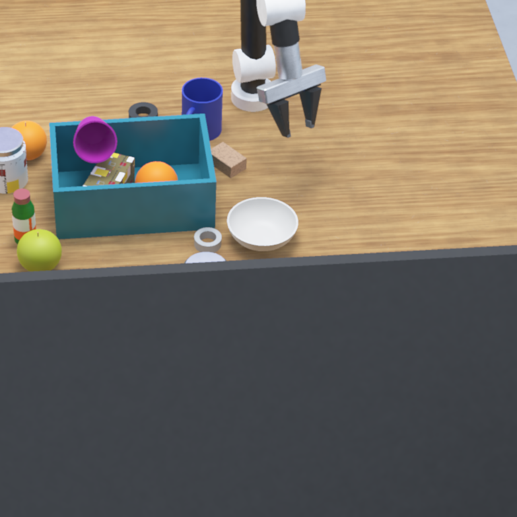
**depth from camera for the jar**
3.01 m.

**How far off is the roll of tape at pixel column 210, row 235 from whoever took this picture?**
2.98 m.

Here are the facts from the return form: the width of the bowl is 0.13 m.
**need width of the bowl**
0.13 m.

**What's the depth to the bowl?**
2.99 m.

